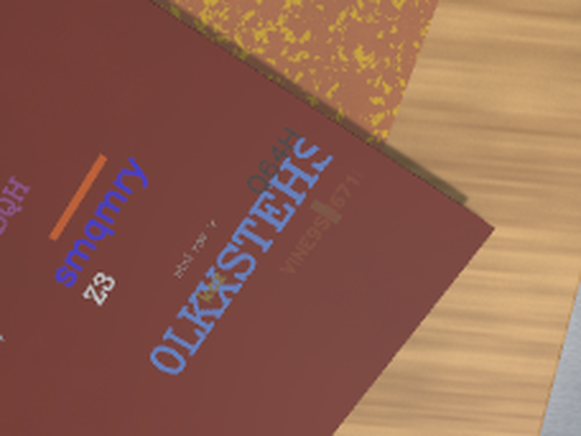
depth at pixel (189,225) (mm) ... 234
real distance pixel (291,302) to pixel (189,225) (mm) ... 39
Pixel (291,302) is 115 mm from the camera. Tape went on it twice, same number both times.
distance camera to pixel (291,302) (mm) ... 115
